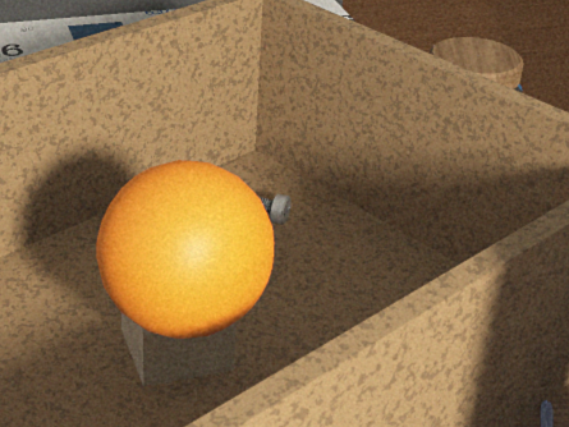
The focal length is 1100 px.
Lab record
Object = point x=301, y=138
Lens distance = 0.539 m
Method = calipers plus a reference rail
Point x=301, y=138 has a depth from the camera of 0.539 m.
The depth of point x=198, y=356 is 0.412 m.
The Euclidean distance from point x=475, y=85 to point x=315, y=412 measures 0.197 m.
